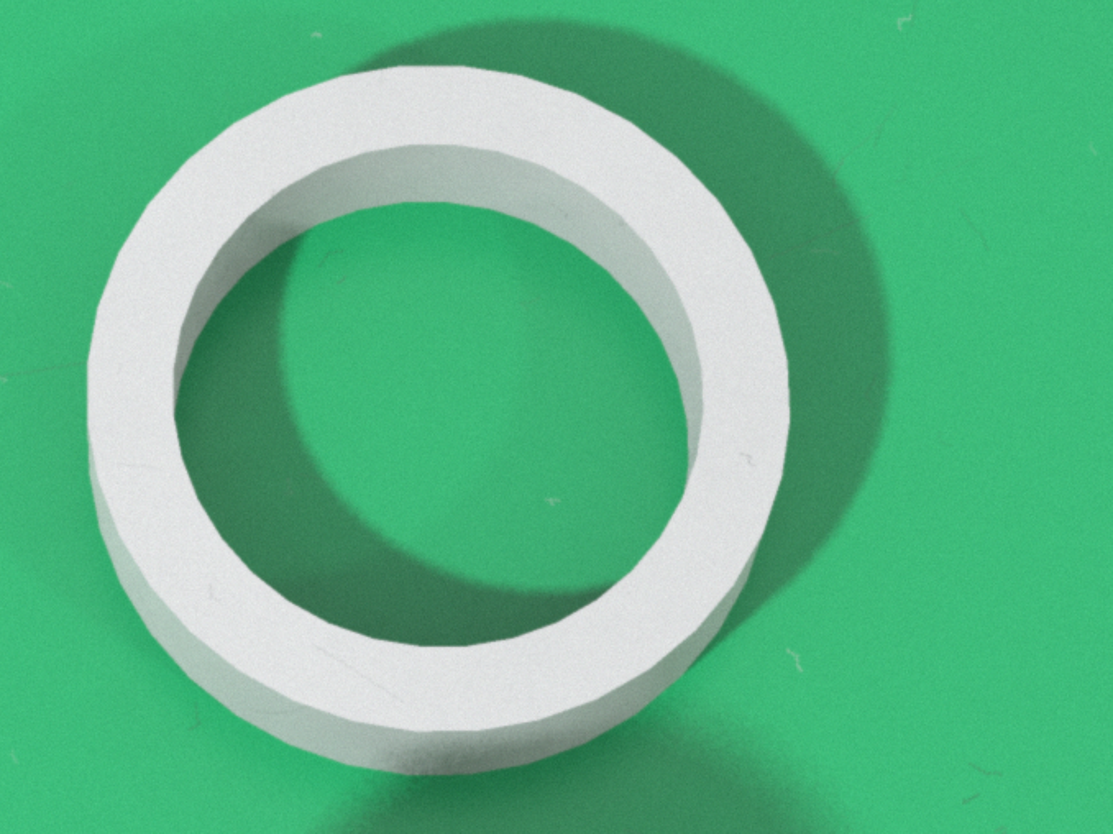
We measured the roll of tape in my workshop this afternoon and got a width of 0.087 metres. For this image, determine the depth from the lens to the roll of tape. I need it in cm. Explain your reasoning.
Real size ≈ 8.7 cm (your figure)
Edge pixels: (87, 420), (788, 420)
Apparent size = 788 − 87 = 701 px
Focal length ≈ 5730 px
Depth = focal length × real size ÷ apparent size = 5730 × 8.7 ÷ 701 = 71.1 cm
